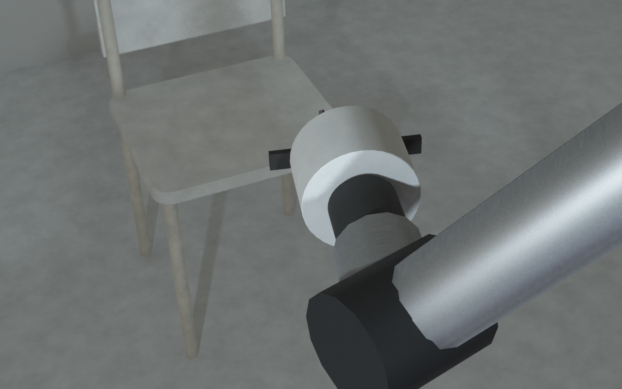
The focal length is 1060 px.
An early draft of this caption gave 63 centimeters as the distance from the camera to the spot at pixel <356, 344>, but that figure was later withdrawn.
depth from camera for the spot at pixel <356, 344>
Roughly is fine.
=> 60 centimeters
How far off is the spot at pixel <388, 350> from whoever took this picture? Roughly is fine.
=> 59 centimeters
